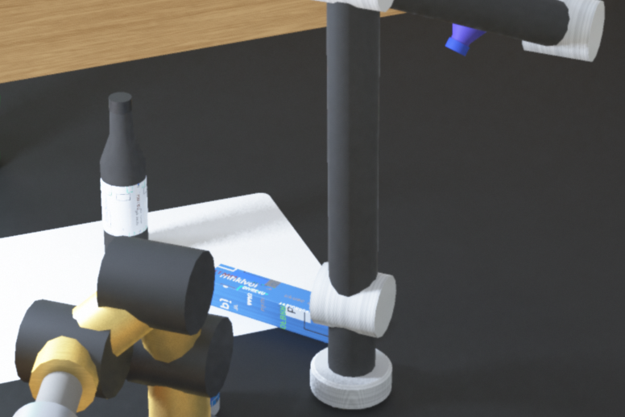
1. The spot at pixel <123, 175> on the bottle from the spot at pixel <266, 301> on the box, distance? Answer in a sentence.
The distance from the spot at pixel <123, 175> on the bottle to the spot at pixel <266, 301> on the box is 0.8 ft.
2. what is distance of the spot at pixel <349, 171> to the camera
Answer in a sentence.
The distance between the lens and the spot at pixel <349, 171> is 6.8 ft.
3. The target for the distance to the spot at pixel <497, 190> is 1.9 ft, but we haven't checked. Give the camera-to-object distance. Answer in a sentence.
In camera coordinates, the spot at pixel <497, 190> has a depth of 8.8 ft.
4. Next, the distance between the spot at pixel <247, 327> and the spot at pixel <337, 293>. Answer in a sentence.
The segment joining the spot at pixel <247, 327> and the spot at pixel <337, 293> has a length of 0.8 ft.
